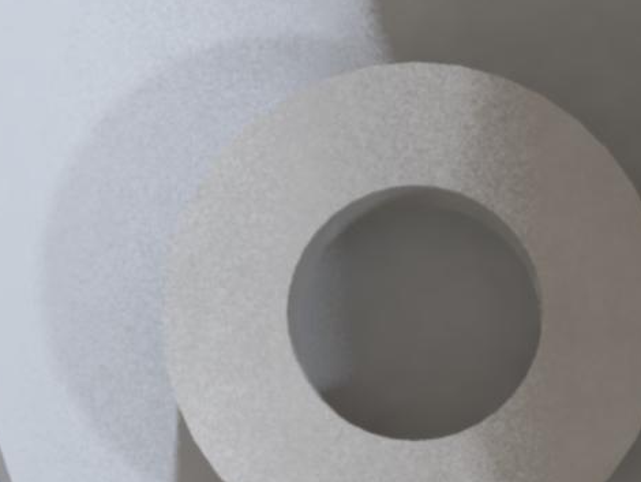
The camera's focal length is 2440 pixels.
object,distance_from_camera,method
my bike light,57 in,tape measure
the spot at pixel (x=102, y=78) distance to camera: 13 in
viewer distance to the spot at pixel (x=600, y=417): 12 in
